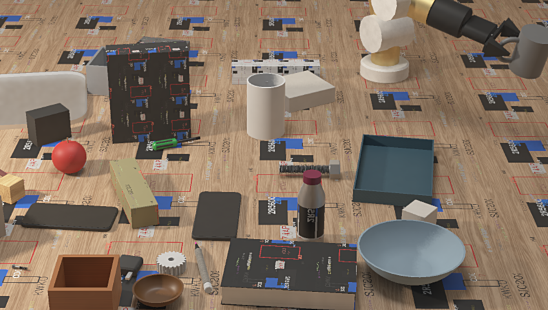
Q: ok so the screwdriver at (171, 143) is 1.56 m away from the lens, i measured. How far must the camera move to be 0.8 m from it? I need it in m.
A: 0.76 m.
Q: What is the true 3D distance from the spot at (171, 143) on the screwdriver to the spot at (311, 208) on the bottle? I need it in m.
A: Approximately 0.35 m.
